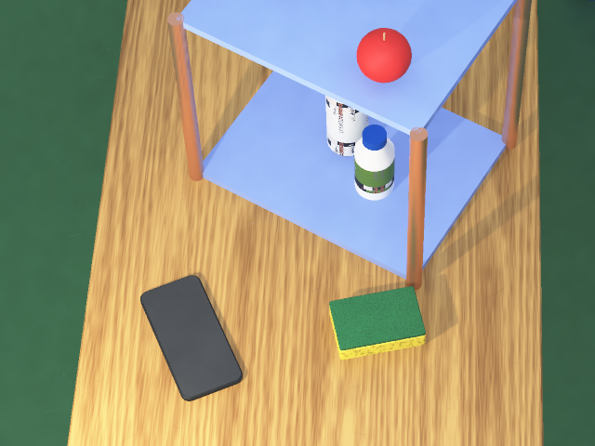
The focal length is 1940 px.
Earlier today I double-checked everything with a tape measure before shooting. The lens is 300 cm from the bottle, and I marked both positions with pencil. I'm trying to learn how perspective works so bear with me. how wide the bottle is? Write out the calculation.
Depth ~ 300.0 cm (given)
Opposite edges: (354, 162), (393, 162)
Apparent size = 393 - 354 = 39 px
Actual size = depth * apparent size / focal length = 300.0 * 39 / 1940 = 6.0 cm
